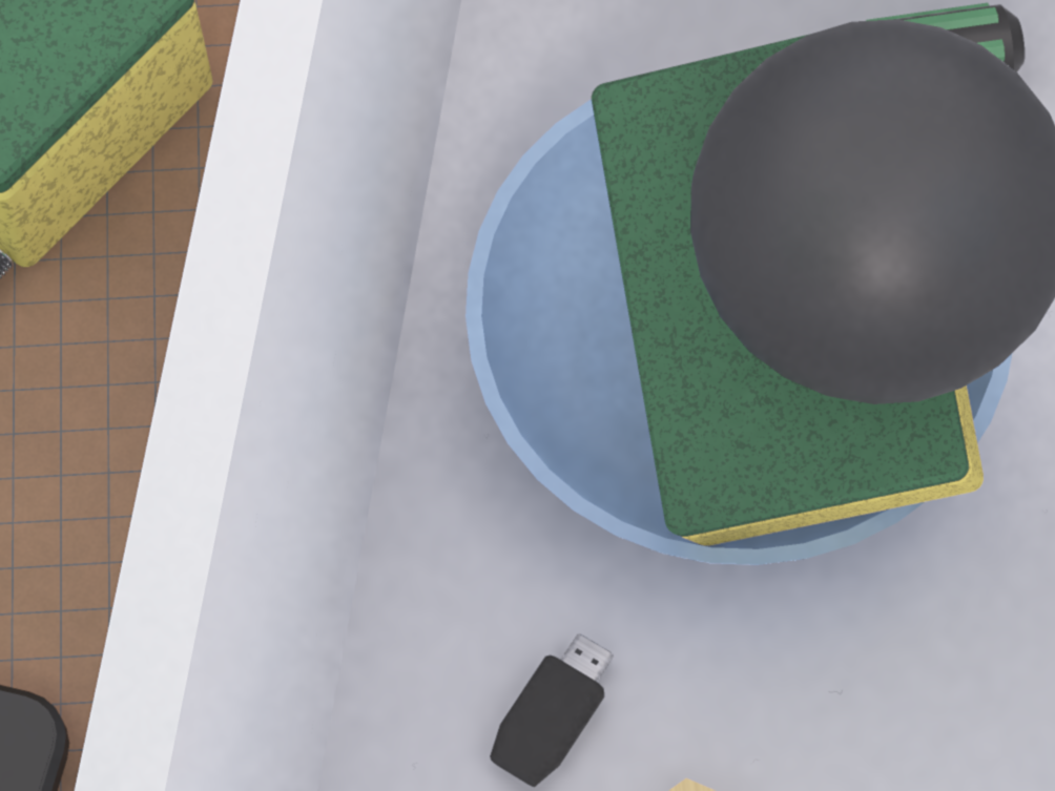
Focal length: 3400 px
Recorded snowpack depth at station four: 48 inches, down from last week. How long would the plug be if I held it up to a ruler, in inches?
1.2 inches.

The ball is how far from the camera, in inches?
Depth: 21.4 inches.

